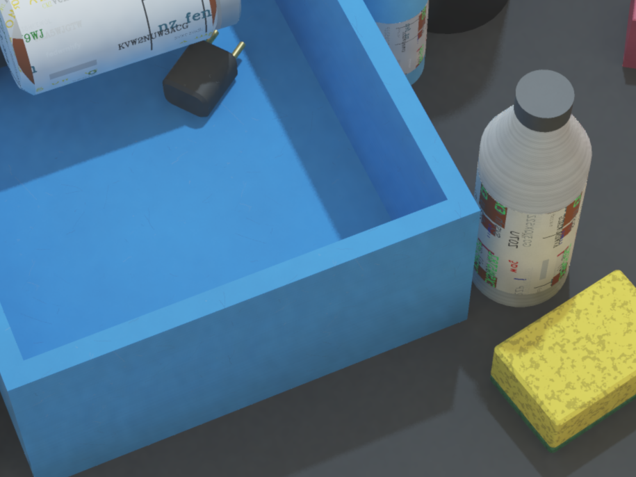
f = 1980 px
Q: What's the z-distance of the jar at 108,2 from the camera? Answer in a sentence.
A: Measured from the camera, the jar at 108,2 is 44 inches away.
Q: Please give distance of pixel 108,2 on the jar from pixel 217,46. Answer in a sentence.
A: As the crow flies, pixel 108,2 on the jar to pixel 217,46 is 4 inches.
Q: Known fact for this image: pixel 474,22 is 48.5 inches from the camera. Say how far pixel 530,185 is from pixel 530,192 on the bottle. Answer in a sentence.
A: The 3D distance between pixel 530,192 on the bottle and pixel 530,185 comes to 0.2 inches.
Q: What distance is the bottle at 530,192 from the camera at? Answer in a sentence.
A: The bottle at 530,192 sits 40.7 inches from the camera.
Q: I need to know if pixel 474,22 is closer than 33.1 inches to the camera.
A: no
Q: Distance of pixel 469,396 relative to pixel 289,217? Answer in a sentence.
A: In the real scene, pixel 289,217 and pixel 469,396 are separated by 6.1 inches, point to point.
